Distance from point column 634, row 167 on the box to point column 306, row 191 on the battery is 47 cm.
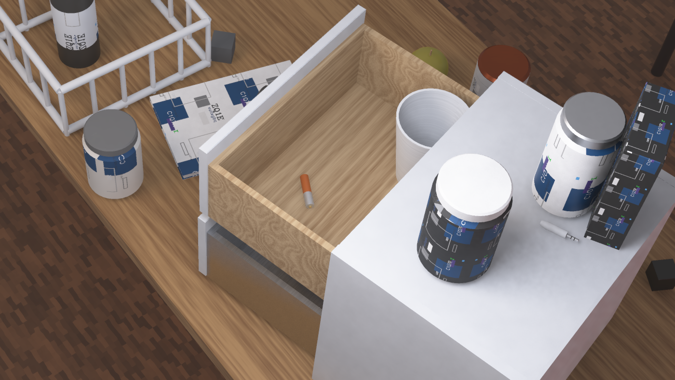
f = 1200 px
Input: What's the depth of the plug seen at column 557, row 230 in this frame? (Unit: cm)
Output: 140.5 cm.
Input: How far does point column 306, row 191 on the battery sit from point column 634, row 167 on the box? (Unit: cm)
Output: 47 cm.
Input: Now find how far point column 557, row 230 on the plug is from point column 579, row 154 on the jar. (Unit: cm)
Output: 12 cm.
